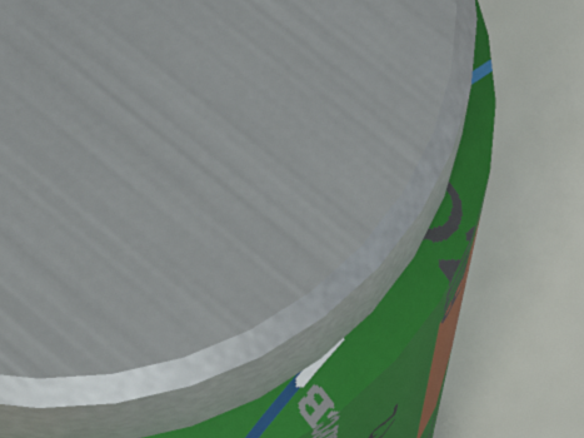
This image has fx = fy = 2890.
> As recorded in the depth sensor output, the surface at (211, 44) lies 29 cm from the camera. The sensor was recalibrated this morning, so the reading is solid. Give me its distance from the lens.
29 cm
